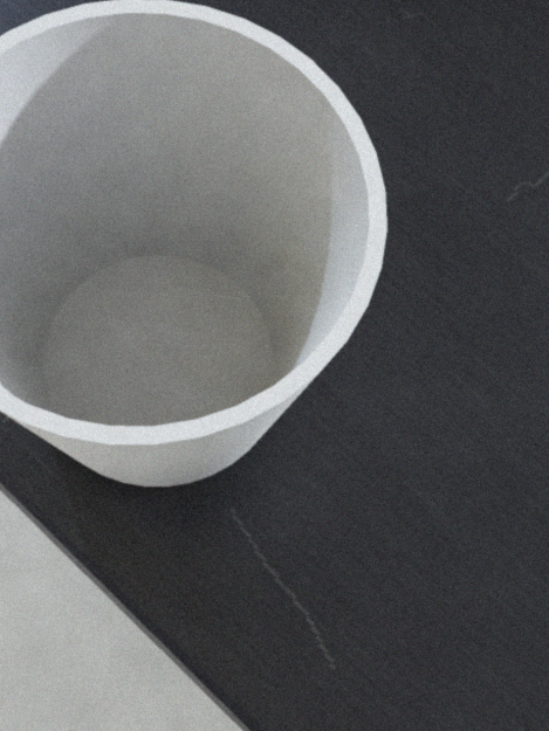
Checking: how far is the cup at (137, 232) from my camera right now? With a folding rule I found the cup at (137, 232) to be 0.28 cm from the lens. I think there's been a mix-up: it looks like 25.3 cm, not 0.28 cm.
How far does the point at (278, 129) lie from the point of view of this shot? Approx. 21.2 cm
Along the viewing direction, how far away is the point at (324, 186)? Approx. 20.7 cm
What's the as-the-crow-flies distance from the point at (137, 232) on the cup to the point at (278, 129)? Approx. 5.4 cm
